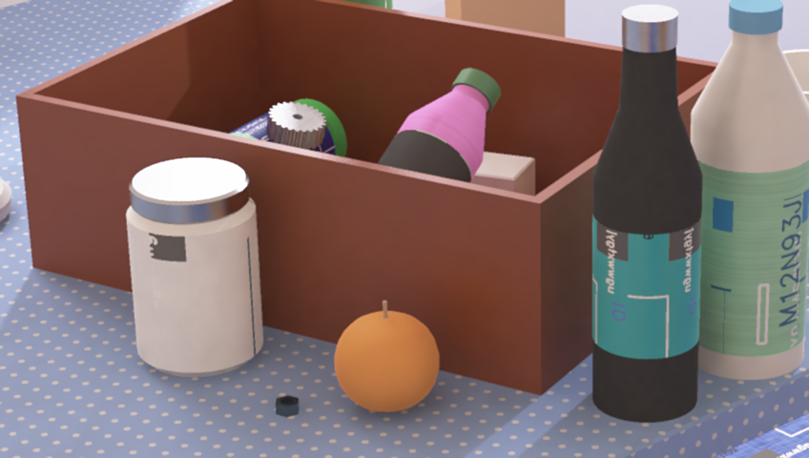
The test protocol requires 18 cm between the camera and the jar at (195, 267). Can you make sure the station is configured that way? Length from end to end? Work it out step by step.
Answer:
Depth ≈ 138.0 cm
Edges: (186, 158), (203, 376)
Apparent size = √((203 − 186)² + (376 − 158)²) = 219 px
Focal length ≈ 2340 px
Actual size = depth × apparent size ÷ focal length = 138.0 × 219 ÷ 2340 = 12.9 cm
